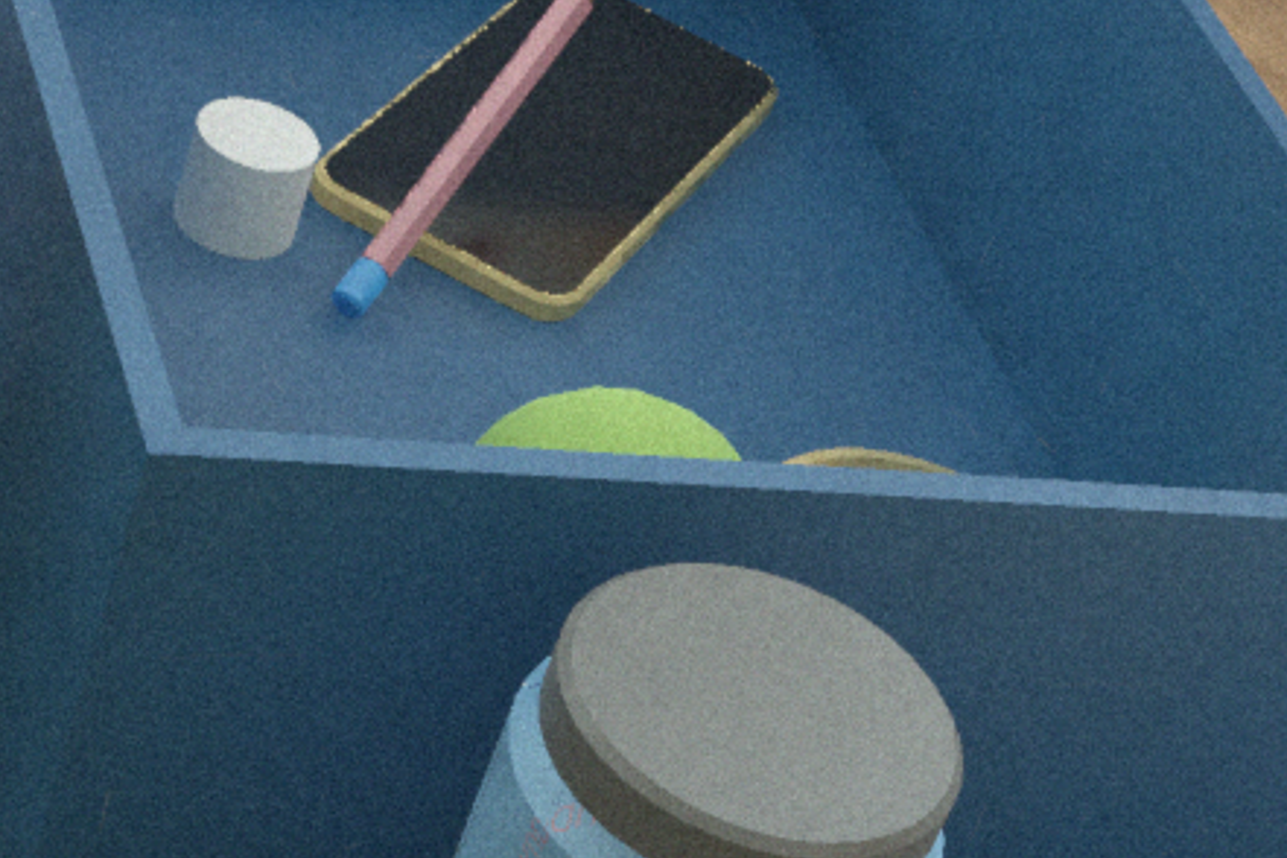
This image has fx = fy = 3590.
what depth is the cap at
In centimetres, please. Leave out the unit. 84.2
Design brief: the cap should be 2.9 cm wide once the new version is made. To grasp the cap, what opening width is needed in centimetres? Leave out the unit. 2.8
